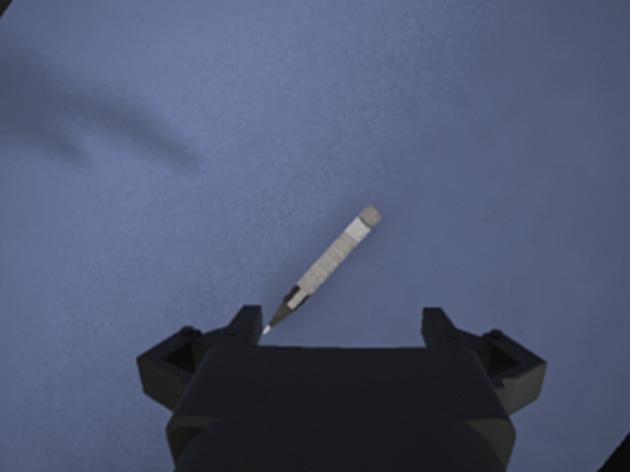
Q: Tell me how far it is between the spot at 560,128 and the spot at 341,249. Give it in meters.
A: 0.157
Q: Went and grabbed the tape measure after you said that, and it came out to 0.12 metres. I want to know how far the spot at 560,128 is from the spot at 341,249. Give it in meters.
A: 0.12
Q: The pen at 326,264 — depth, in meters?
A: 0.186
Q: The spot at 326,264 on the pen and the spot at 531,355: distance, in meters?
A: 0.107
